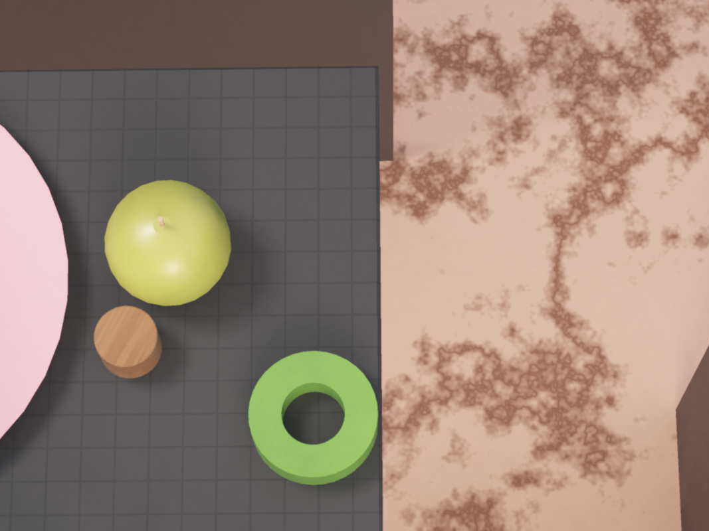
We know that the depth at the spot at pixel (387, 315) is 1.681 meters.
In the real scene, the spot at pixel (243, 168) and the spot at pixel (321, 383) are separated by 0.107 meters, point to point.
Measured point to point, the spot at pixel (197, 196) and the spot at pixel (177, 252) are 0.028 meters apart.
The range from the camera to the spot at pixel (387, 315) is 1.681 meters.
